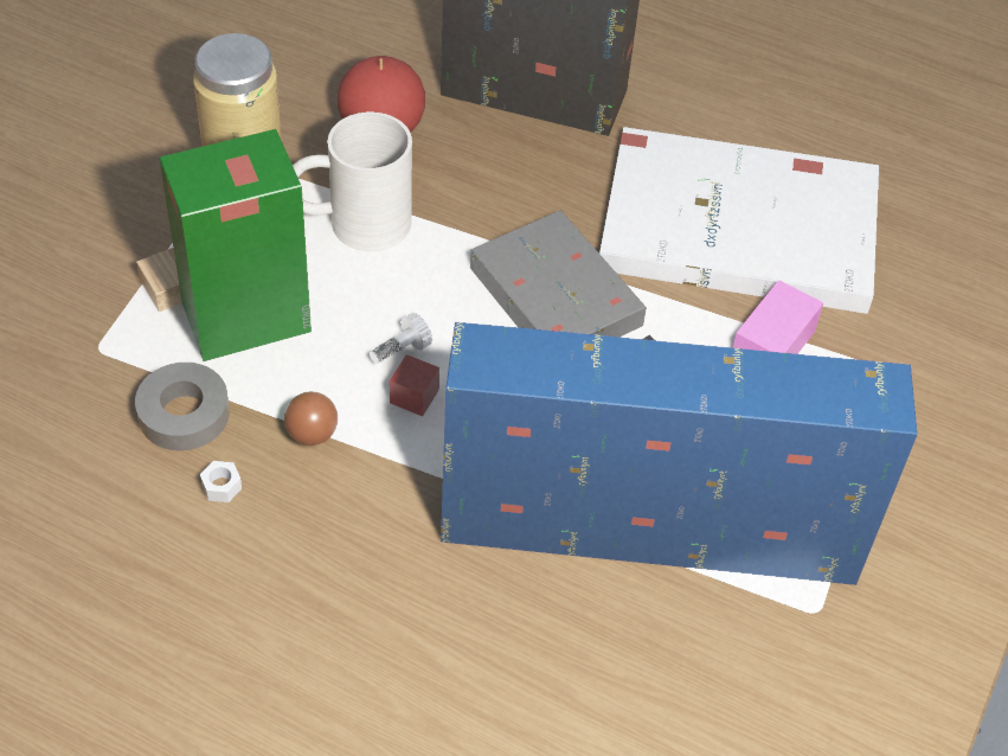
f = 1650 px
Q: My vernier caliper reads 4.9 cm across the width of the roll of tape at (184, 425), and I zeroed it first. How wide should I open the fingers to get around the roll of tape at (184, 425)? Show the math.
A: Physical size ≈ 4.9 cm (as stated)
Answer: 4.9 cm
